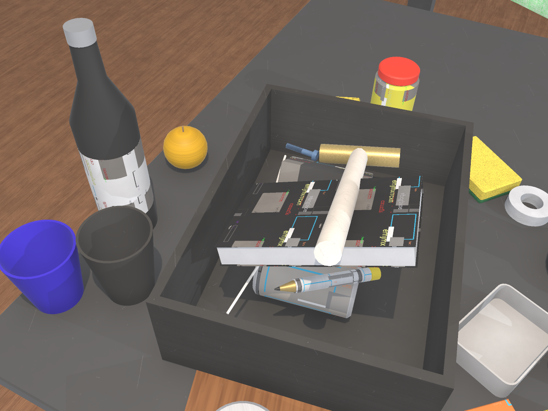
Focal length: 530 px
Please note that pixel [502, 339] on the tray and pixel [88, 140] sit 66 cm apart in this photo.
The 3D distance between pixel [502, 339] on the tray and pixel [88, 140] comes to 66 cm.
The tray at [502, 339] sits 77.8 cm from the camera.
